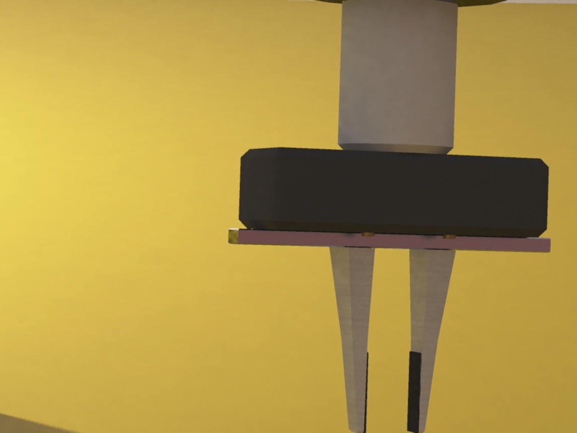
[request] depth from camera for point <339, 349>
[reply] 2.166 meters
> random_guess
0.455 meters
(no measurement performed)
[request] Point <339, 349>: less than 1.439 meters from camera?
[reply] no
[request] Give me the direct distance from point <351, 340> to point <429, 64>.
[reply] 0.111 meters
